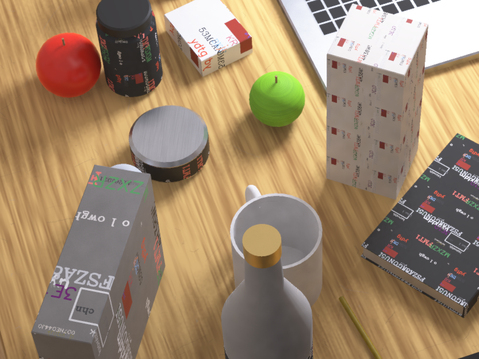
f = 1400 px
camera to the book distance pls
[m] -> Roughly 1.41 m.
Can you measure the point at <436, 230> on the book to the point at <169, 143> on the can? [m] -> Roughly 0.29 m.
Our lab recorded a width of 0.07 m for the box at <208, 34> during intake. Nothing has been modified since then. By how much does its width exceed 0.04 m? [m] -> 0.03 m.
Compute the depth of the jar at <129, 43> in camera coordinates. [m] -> Roughly 1.47 m.
